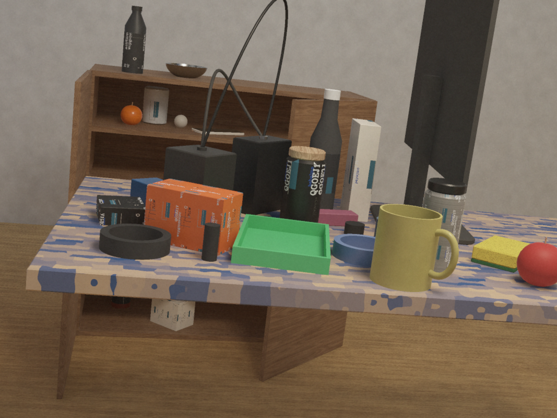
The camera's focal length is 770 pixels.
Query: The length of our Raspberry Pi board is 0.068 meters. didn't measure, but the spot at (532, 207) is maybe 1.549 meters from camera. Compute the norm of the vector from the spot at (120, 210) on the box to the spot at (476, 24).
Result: Just about 0.619 meters.
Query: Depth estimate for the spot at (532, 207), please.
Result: The spot at (532, 207) sits about 3.832 meters away.
